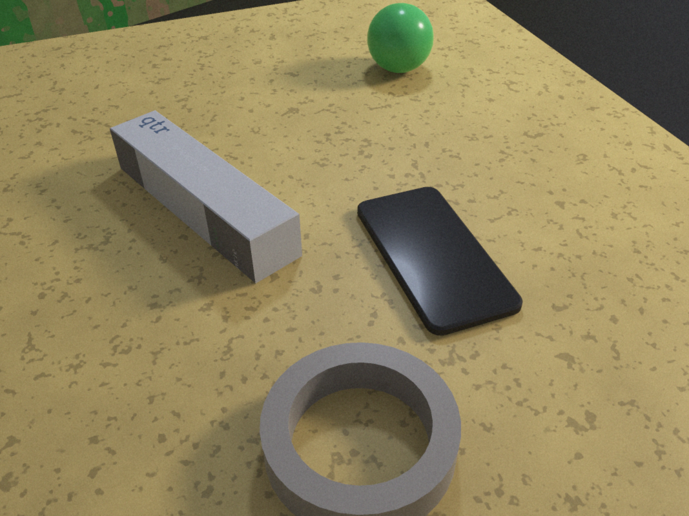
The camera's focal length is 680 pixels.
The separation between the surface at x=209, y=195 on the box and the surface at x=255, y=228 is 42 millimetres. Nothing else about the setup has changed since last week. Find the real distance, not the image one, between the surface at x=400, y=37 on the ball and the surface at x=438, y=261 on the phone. 228 millimetres
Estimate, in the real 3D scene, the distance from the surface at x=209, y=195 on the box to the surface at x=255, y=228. 42 millimetres
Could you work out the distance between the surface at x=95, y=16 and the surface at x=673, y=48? 1978 millimetres
